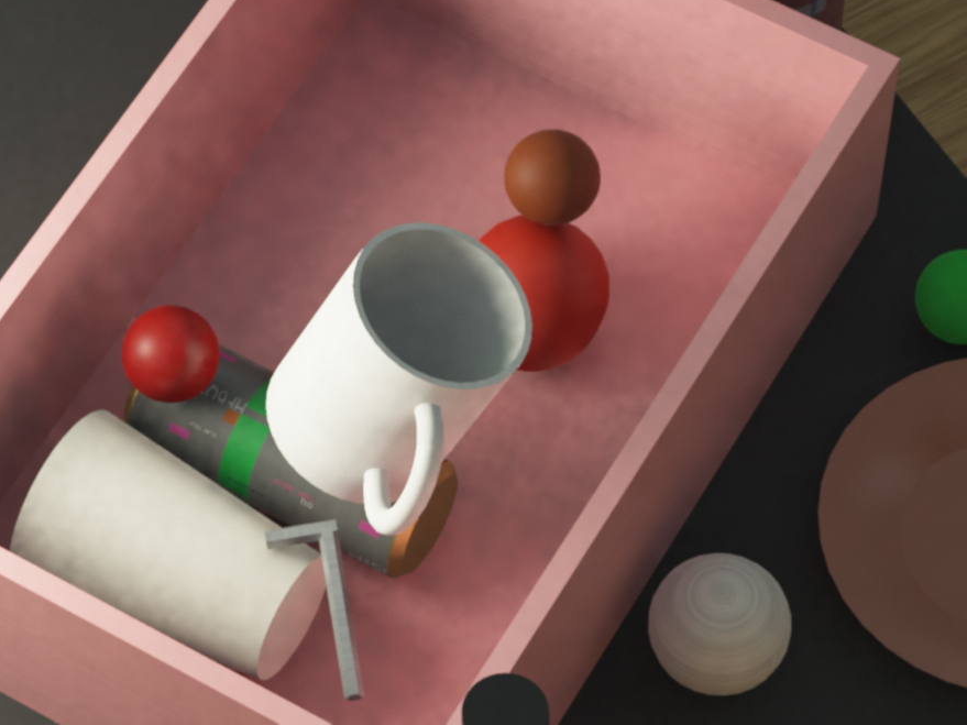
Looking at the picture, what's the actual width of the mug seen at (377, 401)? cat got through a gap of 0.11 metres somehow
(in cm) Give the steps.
Distance ≈ 155.9 cm
Endpoints: (319, 309), (474, 419)
Span in pixels = √((474 - 319)² + (419 - 309)²) = 190 px
Focal length ≈ 4030 px
True span = distance × span in pixels / focal length = 155.9 × 190 / 4030 = 7.4 cm
